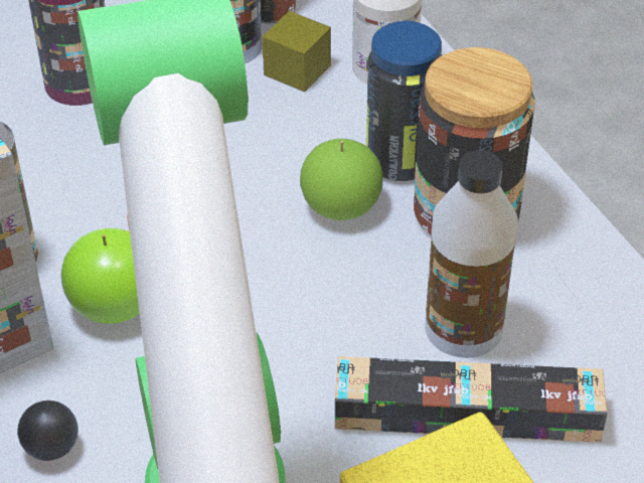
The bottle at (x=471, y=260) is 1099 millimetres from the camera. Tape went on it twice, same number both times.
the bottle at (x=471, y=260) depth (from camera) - 1099 millimetres
